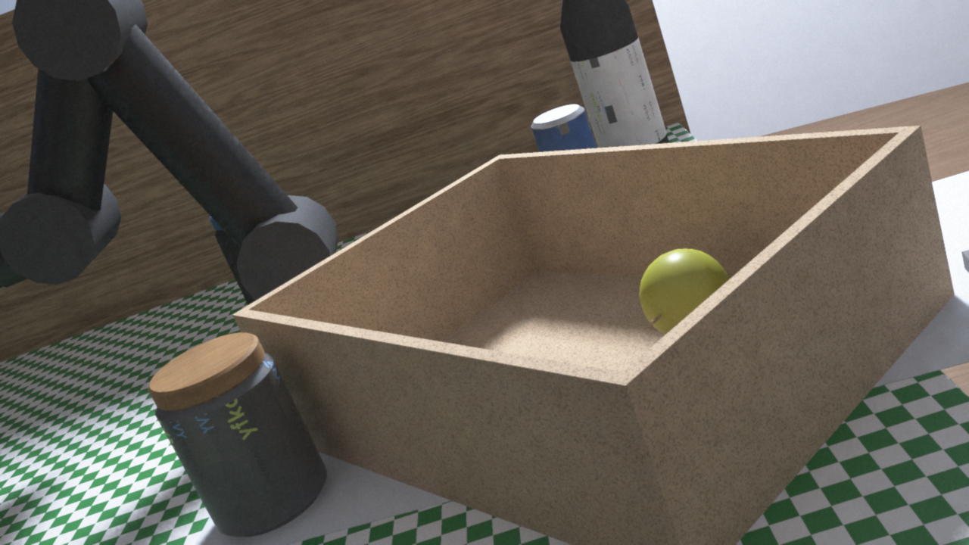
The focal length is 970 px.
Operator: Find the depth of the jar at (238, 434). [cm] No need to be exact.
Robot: Depth: 64 cm.
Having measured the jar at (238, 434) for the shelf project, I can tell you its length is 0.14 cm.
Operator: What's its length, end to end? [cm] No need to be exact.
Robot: About 14 cm, going by the photo. Is 0.14 cm a typo?
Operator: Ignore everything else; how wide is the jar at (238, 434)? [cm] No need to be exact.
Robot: Approximately 8 cm.
